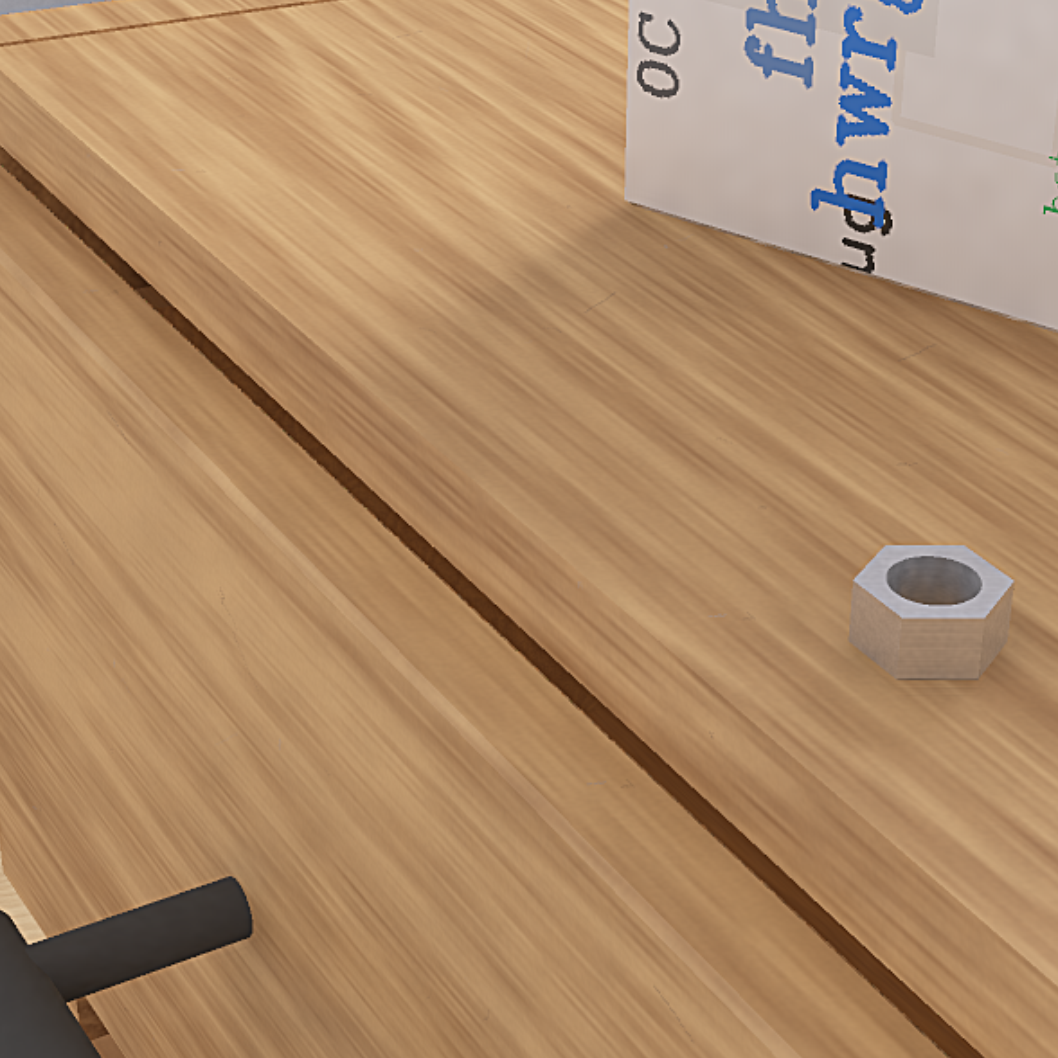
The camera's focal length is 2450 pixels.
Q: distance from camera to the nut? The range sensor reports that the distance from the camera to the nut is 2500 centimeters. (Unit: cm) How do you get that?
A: 2500 centimeters can't be right, so I'll go by the picture.
True size ≈ 1.4 cm
Endpoints: (851, 612), (1010, 612)
Apparent size = 1010 - 851 = 159 px
Depth = focal length * true size / apparent size = 2450 * 1.4 / 159 = 21.6 cm
